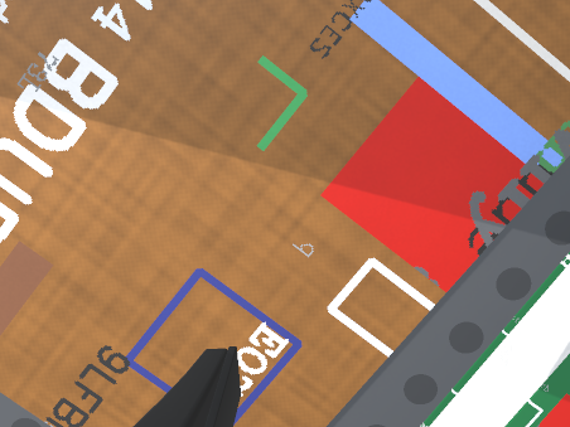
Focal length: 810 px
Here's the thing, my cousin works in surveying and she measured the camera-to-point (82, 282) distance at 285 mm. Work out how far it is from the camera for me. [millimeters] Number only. 285
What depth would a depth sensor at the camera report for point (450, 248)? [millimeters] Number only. 268
